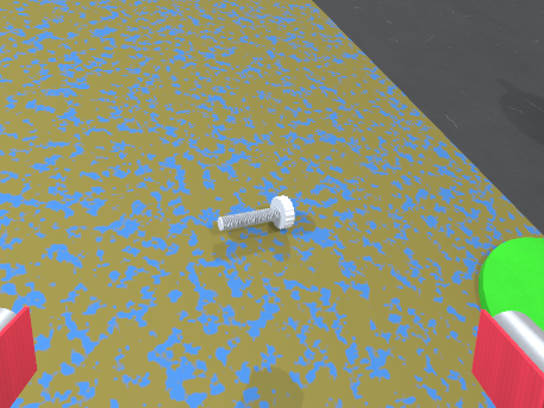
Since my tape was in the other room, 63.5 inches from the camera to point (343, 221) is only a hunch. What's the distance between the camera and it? 8.8 inches
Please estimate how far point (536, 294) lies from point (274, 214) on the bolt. 4.8 inches
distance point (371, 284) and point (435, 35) 12.4 inches
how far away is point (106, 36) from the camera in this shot 11.5 inches
